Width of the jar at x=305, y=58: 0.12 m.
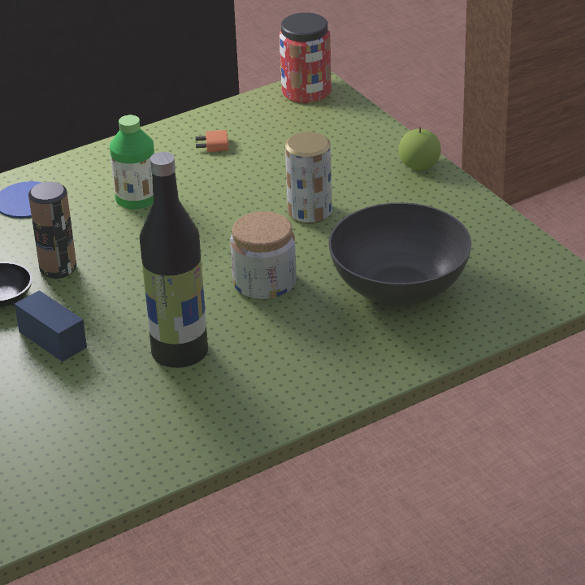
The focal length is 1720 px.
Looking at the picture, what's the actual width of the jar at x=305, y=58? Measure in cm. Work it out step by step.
Physical size ≈ 12.0 cm (your figure)
Answer: 12.0 cm
